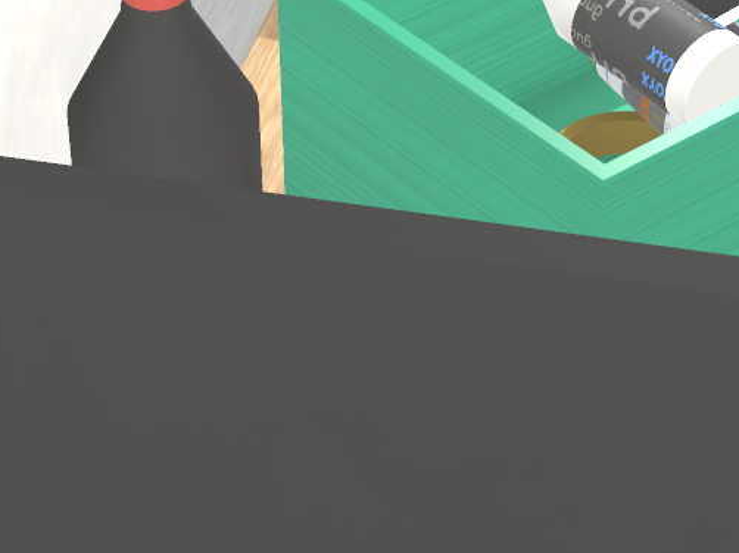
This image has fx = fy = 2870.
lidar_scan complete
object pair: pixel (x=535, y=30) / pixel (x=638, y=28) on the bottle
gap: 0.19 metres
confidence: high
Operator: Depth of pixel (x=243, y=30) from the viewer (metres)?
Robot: 2.8 metres
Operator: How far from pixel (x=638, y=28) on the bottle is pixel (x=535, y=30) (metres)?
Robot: 0.19 metres
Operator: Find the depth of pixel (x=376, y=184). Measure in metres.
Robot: 1.51 metres
